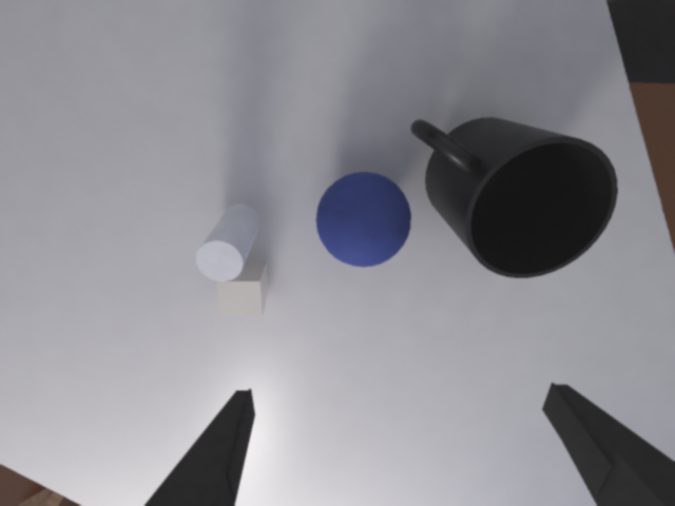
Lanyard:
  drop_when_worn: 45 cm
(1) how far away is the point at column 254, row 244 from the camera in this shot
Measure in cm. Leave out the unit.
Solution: 29
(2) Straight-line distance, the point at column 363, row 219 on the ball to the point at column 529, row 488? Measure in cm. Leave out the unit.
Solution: 48.5
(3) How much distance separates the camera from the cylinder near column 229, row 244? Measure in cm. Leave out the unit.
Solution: 21.5
